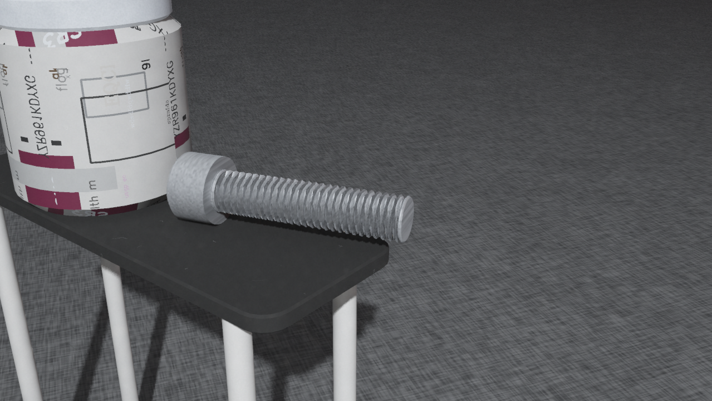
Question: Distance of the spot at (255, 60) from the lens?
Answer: The depth is 169.8 cm.

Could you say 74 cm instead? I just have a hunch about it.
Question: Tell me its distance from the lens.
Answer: Close to 169.8 cm.

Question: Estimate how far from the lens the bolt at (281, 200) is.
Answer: About 30.3 cm.

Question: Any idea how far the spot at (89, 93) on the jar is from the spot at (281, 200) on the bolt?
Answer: Estimated: 9.5 cm.

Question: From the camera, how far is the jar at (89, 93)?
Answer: The camera is 30.5 cm from the jar at (89, 93).

